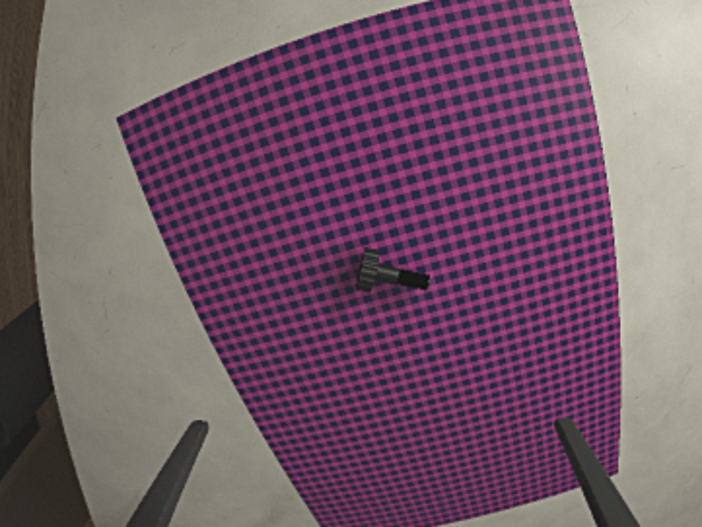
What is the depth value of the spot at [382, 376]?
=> 29 cm.
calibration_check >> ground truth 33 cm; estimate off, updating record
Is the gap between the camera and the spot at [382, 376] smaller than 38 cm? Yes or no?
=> Yes.
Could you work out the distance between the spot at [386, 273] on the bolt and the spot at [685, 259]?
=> 23 cm.
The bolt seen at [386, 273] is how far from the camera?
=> 28 cm.
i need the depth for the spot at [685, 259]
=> 28 cm.
